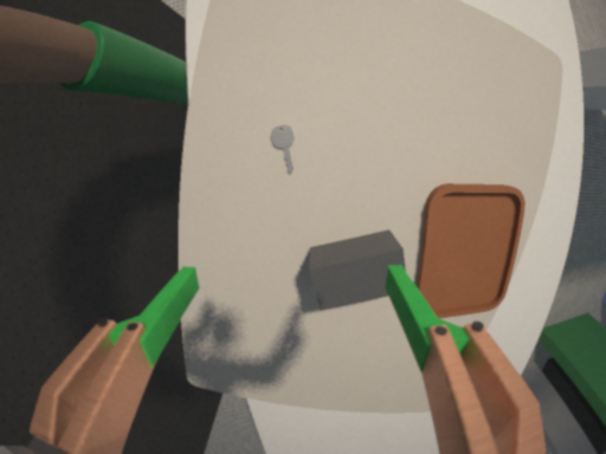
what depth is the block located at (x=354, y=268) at 0.254 m.
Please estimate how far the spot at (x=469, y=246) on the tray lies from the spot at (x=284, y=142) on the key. 0.24 m.
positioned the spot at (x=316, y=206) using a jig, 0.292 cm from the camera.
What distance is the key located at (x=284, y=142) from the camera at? 0.27 m.
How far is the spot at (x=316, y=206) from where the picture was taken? It looks closer to 0.292 m, so I'd double-check that 0.292 cm.
